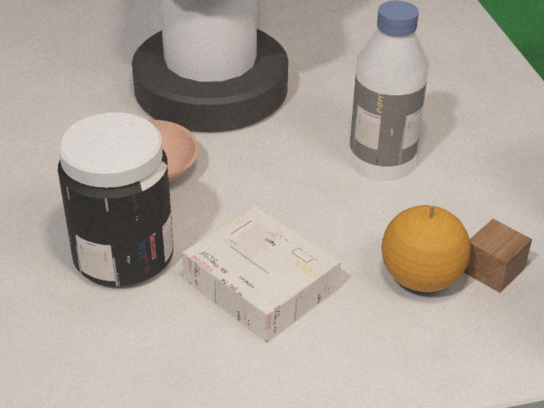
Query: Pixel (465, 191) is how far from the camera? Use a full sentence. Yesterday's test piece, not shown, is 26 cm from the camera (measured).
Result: The distance from the camera to pixel (465, 191) is 75.8 cm.
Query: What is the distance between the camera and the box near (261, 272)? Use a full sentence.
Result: Measured from the camera, the box near (261, 272) is 64.5 cm away.
